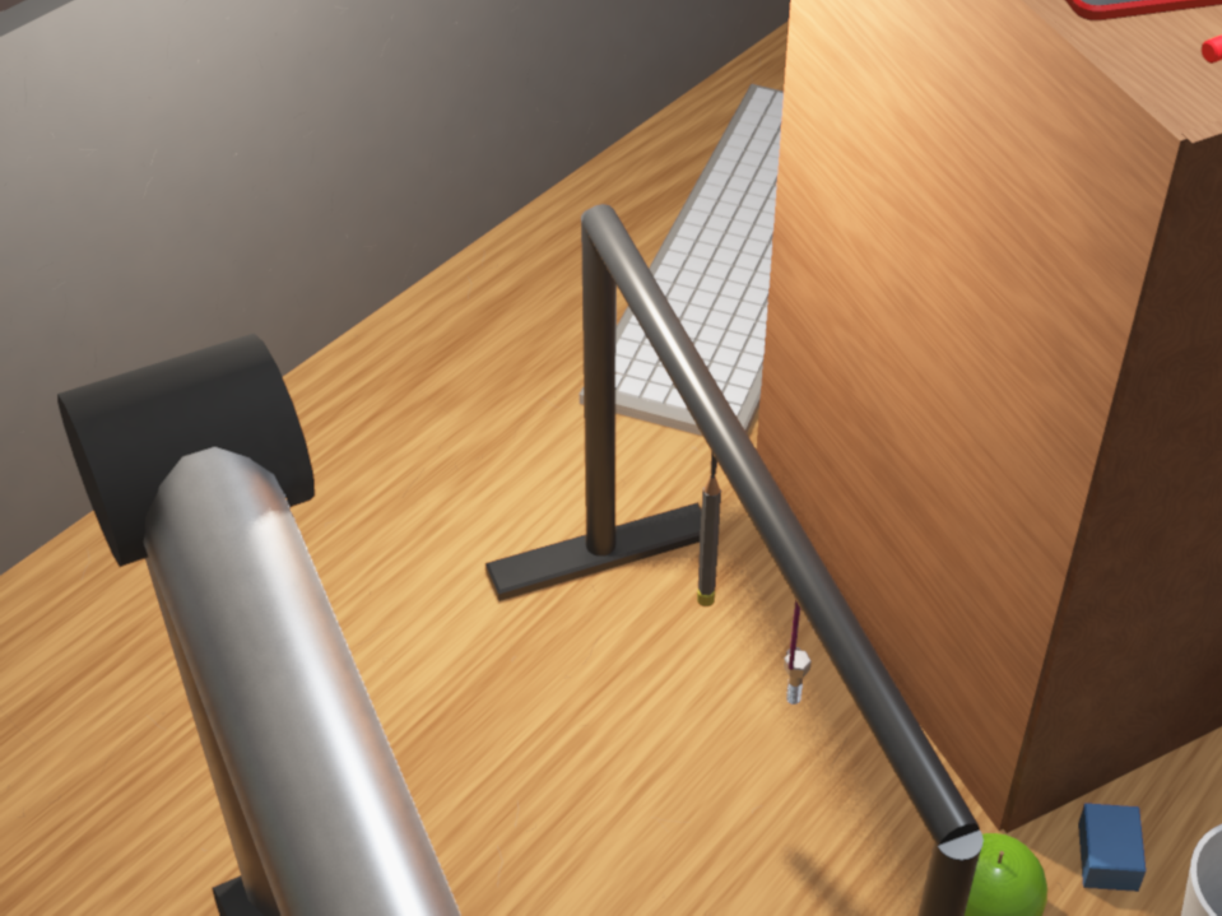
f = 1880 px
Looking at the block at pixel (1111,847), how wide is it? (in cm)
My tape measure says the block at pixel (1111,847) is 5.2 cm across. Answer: 5.2 cm
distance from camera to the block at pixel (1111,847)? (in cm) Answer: 152 cm
